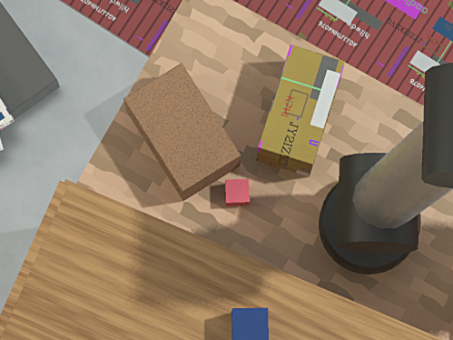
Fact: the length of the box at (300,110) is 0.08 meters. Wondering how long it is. The true length of the box at (300,110), not its pixel size, is 0.08 meters.
